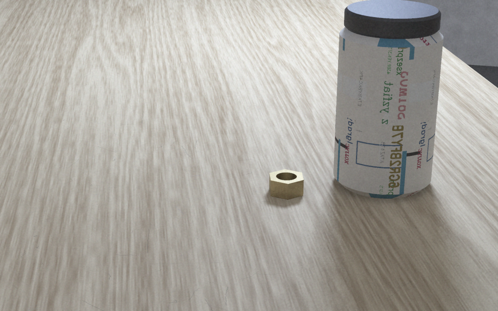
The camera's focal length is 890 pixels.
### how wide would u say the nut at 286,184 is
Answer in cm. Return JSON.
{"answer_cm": 2.6}

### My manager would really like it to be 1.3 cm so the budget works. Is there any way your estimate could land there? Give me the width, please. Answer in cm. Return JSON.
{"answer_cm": 2.6}

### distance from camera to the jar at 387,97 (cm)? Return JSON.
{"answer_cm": 65.3}

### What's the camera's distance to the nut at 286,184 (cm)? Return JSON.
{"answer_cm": 68.1}

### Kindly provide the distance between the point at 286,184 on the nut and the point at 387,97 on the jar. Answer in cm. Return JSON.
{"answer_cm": 10.2}

